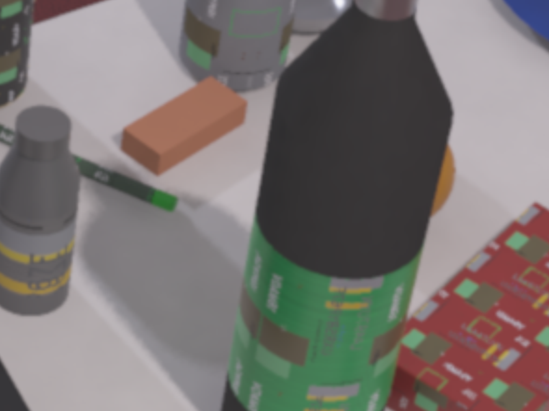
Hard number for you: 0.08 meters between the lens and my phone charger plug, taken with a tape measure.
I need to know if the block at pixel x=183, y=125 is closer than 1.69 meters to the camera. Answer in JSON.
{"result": true}

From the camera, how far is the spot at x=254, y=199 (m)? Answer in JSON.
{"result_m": 1.44}

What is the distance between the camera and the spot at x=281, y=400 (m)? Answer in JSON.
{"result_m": 1.23}

